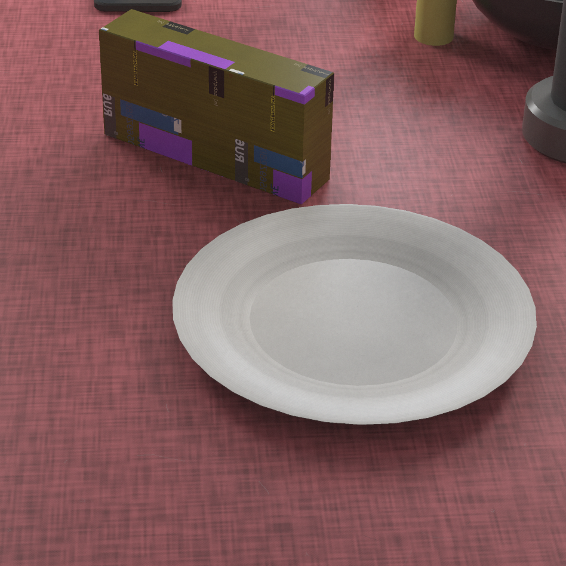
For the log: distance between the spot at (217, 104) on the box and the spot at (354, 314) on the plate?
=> 20.7 centimetres
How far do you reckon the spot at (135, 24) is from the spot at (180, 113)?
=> 7.6 centimetres
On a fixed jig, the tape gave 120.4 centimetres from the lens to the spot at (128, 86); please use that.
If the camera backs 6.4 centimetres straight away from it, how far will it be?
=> 126.8 centimetres
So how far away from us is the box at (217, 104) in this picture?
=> 116.4 centimetres
